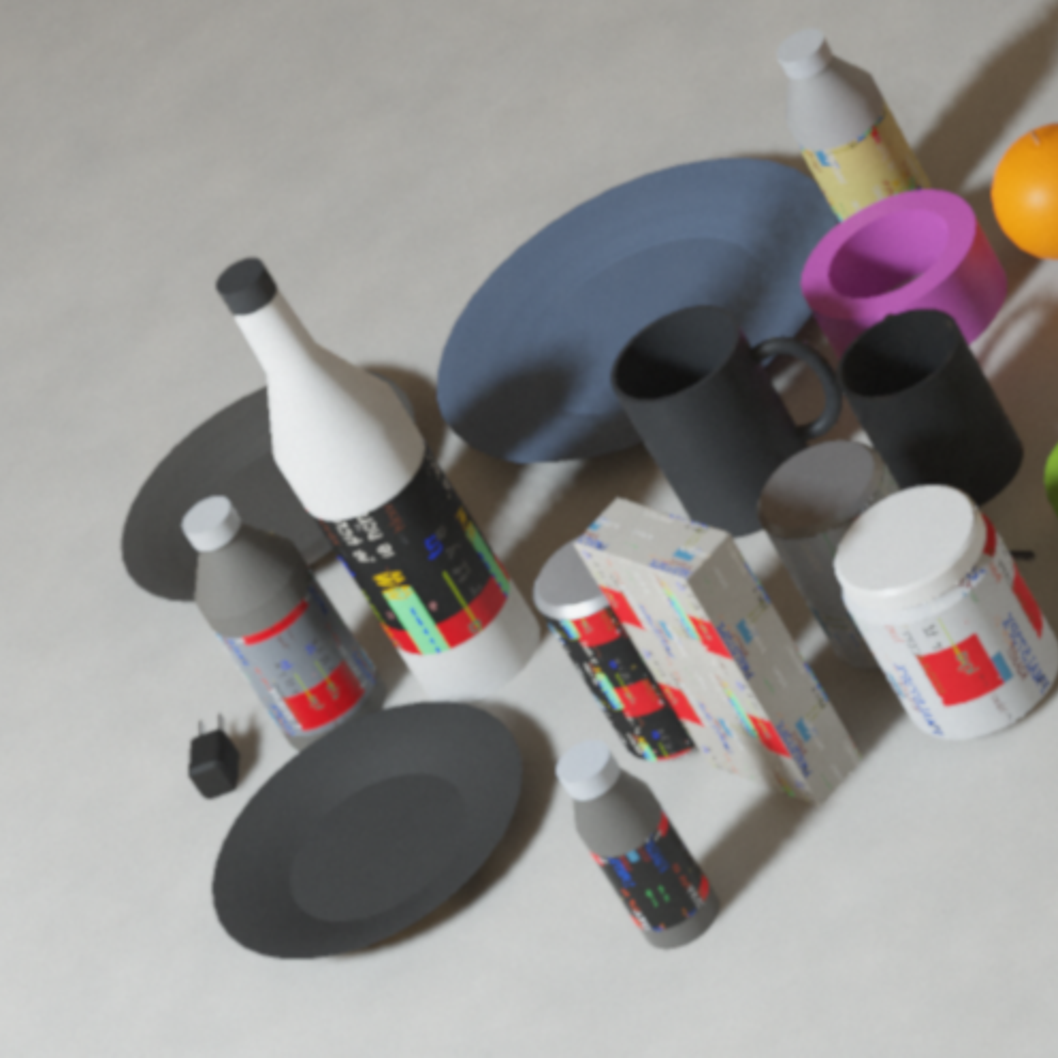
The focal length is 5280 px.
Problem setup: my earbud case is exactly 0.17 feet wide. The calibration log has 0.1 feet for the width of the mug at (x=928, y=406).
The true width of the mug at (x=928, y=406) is 0.1 feet.
